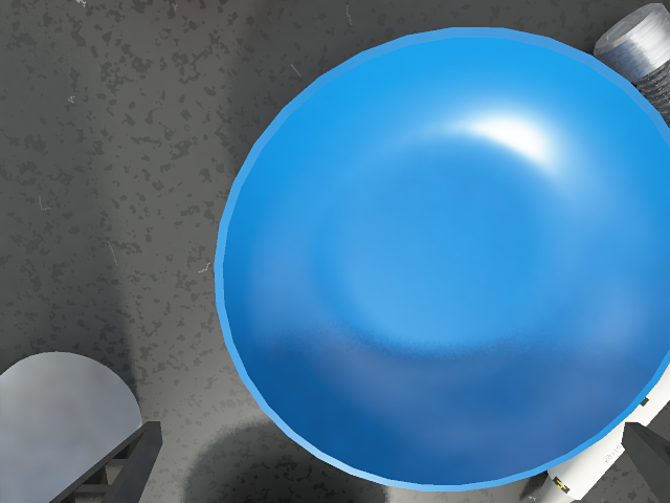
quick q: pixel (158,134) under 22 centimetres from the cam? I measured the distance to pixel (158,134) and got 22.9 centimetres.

nope

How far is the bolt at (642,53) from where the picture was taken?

19.7 centimetres

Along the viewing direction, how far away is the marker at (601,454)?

25.3 centimetres

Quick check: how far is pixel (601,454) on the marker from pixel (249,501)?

17.3 centimetres

